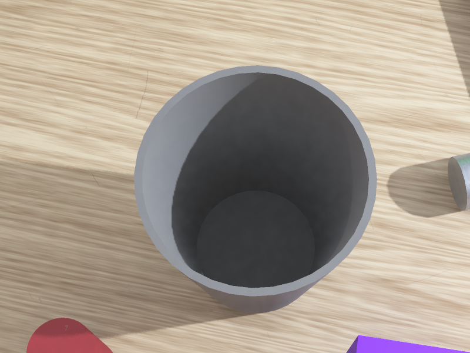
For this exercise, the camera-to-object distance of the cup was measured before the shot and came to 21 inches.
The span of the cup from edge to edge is 4 inches.
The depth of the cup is 21 inches.
